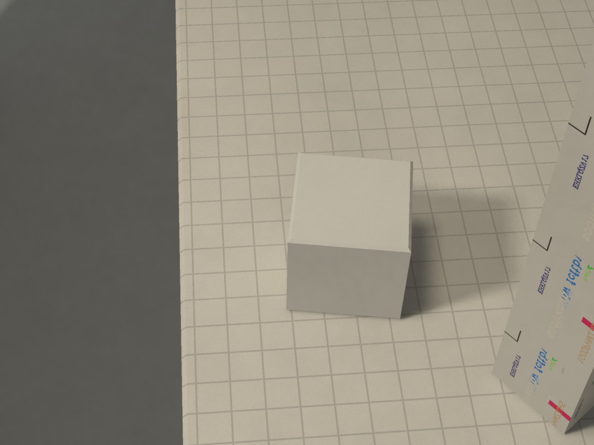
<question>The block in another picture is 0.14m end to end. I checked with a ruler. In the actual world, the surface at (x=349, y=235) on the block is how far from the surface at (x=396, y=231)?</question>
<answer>Approximately 0.018m.</answer>
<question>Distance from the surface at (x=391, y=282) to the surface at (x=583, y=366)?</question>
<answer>Roughly 0.081m in a straight line.</answer>
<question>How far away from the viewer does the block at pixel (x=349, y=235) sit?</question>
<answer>About 0.398m from the camera.</answer>
